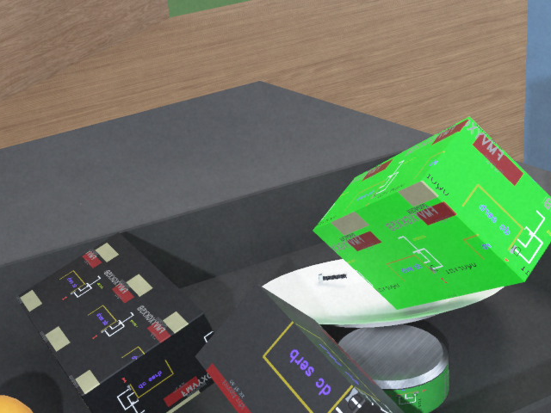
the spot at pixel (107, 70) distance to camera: 4.34 metres.
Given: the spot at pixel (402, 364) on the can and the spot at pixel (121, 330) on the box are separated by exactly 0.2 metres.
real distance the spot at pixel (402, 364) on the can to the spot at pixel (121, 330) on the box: 0.2 metres.
